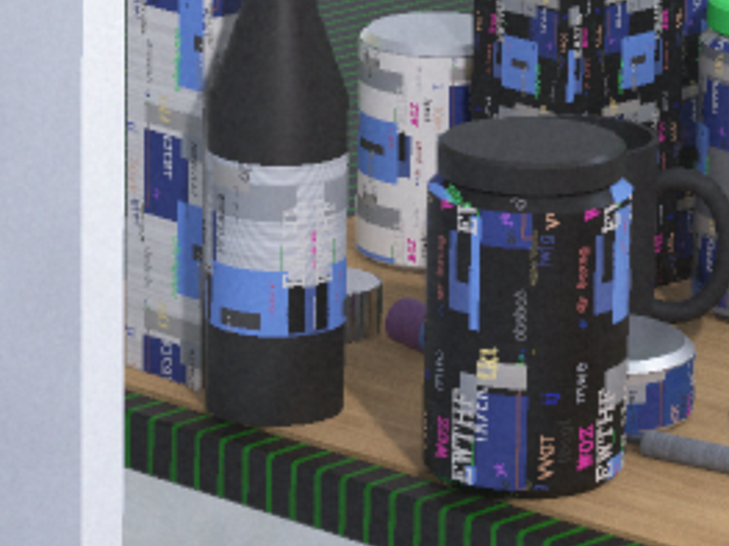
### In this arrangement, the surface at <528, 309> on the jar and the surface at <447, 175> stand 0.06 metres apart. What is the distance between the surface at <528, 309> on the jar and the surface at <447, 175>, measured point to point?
0.06 metres.

